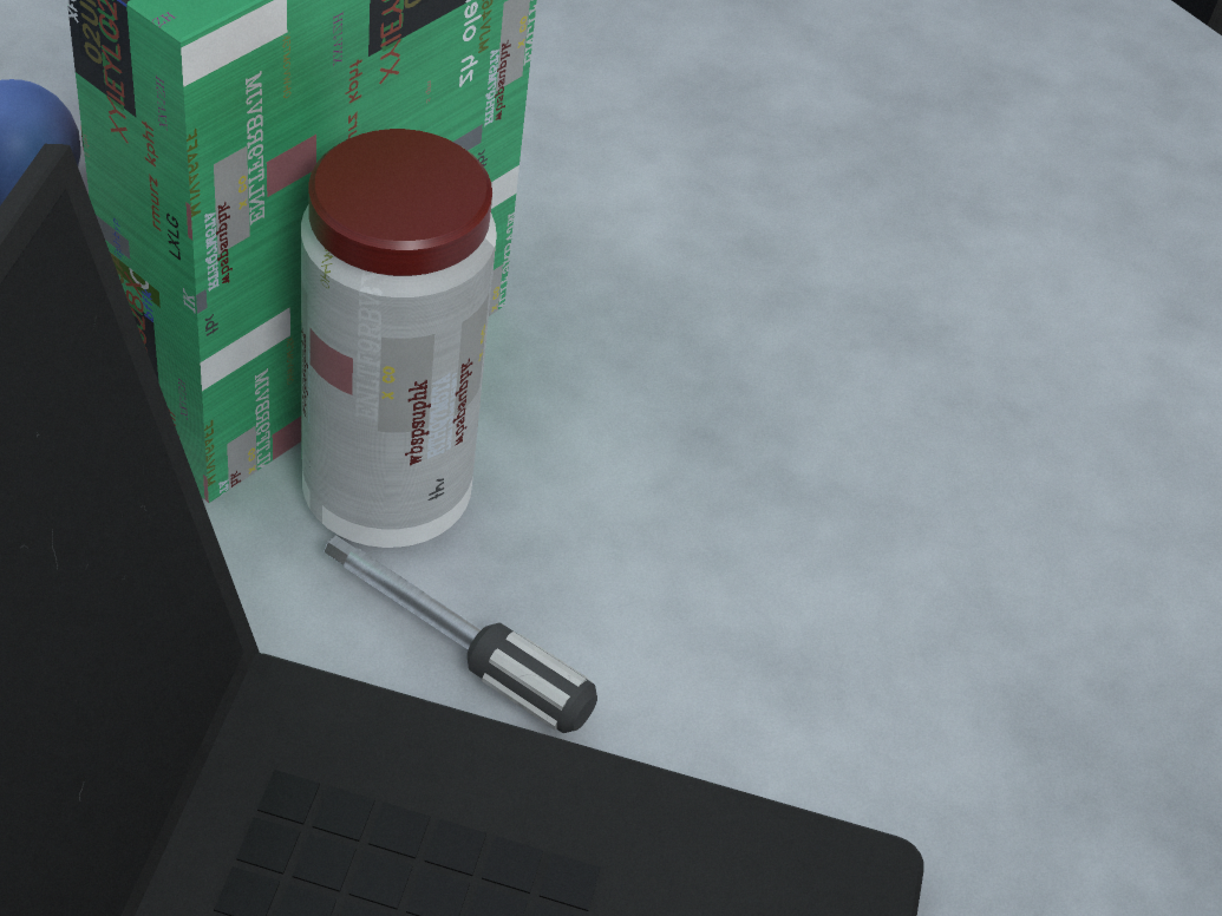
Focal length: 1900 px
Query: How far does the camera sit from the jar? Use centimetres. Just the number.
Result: 61.8
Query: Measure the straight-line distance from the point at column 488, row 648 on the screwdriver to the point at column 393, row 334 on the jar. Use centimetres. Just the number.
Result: 11.7
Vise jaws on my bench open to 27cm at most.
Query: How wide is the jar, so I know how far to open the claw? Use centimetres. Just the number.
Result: 6.2
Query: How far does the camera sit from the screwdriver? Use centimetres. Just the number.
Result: 65.5
